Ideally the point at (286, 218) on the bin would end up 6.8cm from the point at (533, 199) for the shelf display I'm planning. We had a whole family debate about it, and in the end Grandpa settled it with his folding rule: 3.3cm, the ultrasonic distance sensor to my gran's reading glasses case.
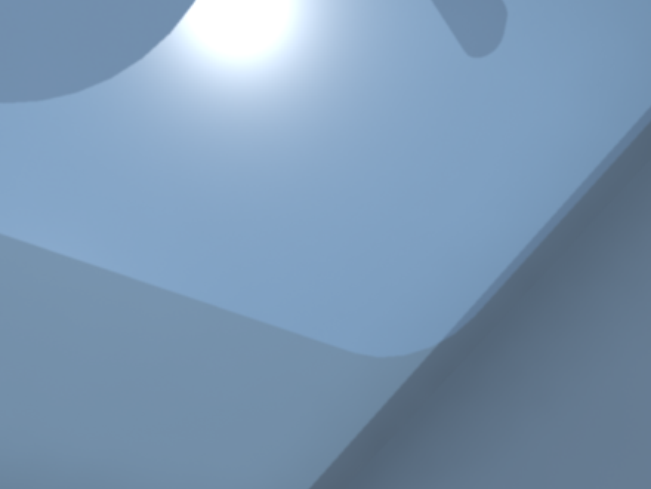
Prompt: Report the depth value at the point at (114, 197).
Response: 15.2cm

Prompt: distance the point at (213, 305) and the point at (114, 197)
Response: 4.1cm

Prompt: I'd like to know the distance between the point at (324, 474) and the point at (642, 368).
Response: 11.3cm

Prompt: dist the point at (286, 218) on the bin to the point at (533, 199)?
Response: 6.6cm

